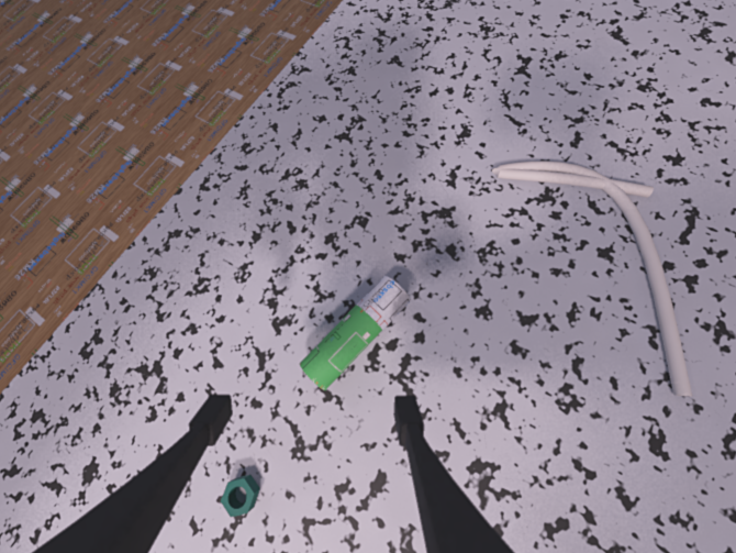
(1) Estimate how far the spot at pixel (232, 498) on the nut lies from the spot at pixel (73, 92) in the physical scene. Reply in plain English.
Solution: The 3D distance between the spot at pixel (232, 498) on the nut and the spot at pixel (73, 92) comes to 83.7 in.
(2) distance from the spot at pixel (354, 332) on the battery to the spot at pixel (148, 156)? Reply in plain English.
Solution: The straight-line distance between the spot at pixel (354, 332) on the battery and the spot at pixel (148, 156) is 61.4 in.
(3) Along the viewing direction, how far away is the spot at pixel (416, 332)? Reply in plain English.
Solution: The depth of the spot at pixel (416, 332) is 7.4 in.
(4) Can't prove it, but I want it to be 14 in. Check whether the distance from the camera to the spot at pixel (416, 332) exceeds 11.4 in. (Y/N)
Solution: N.
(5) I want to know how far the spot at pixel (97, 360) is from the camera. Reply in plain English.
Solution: The distance between the lens and the spot at pixel (97, 360) is 7.9 in.
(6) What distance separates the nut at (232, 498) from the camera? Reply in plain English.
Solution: The distance between the lens and the nut at (232, 498) is 6.4 in.
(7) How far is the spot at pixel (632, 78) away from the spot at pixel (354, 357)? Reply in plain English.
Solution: Between the spot at pixel (632, 78) and the spot at pixel (354, 357), the distance is 10.8 in.
